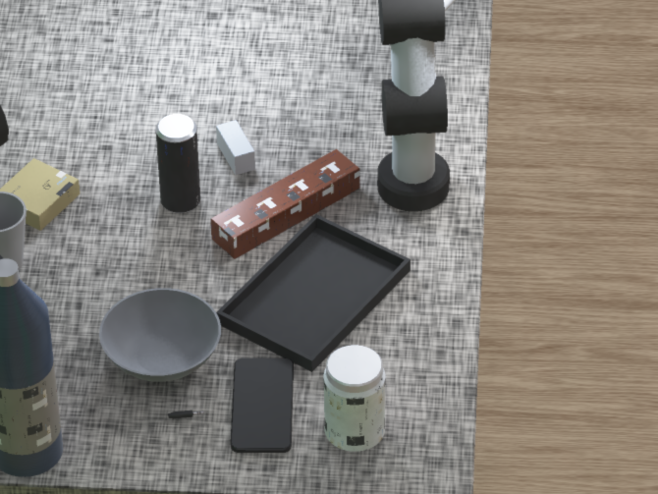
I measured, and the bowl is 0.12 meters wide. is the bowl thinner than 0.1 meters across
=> no
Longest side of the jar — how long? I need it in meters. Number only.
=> 0.1
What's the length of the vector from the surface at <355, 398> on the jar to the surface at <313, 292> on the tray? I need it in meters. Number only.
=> 0.24
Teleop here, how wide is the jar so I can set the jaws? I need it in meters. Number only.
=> 0.06
